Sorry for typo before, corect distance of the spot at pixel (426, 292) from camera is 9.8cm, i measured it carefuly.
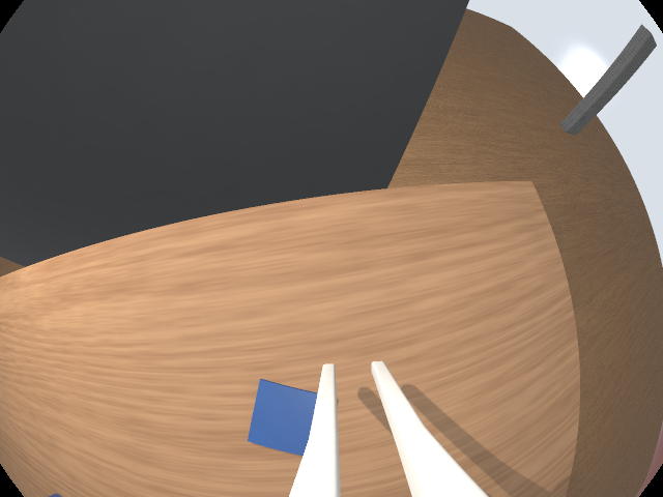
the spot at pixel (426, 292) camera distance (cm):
9.8
